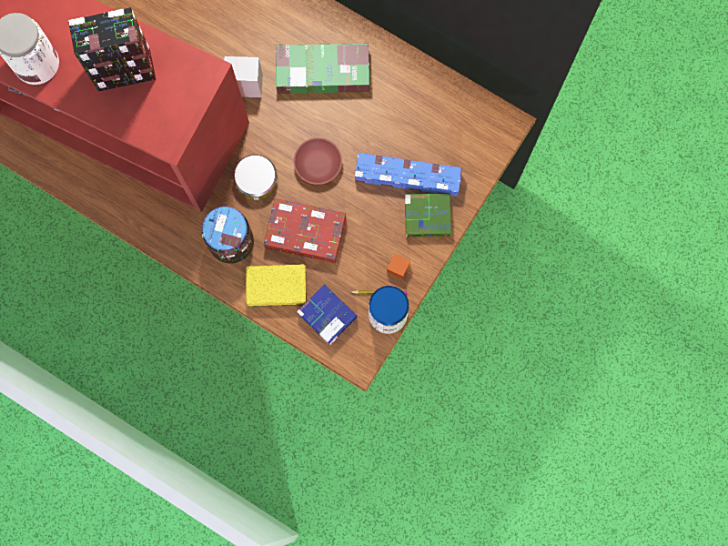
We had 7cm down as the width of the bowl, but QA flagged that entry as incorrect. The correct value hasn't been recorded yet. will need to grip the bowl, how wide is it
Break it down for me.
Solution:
Distance from the camera ~ 235.2 cm
Edge pixels: (294, 161), (341, 161)
Span in pixels = 341 - 294 = 47 px
Focal length ~ 1200 px
Actual span = distance from the camera * span in pixels / focal length = 235.2 * 47 / 1200 = 9.2 cm
